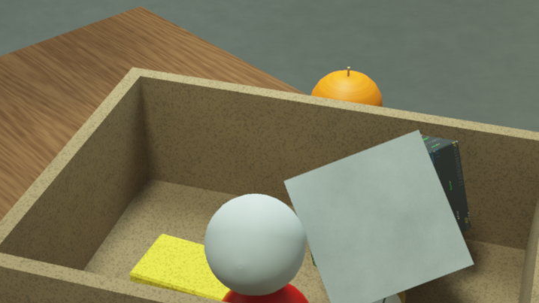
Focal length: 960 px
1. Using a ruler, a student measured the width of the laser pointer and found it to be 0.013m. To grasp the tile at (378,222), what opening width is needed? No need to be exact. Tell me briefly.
About 0.11m.
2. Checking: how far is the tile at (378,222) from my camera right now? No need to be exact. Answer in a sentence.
I'd estimate 0.71m.
